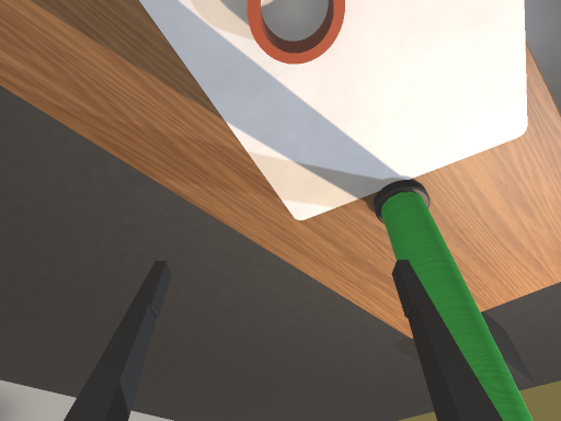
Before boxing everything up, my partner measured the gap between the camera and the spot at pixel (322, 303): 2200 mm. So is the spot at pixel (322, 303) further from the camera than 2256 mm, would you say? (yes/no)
no
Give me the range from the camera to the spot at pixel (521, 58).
375 mm
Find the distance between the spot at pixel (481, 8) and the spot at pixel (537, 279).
590 mm
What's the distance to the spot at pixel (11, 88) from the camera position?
400 mm
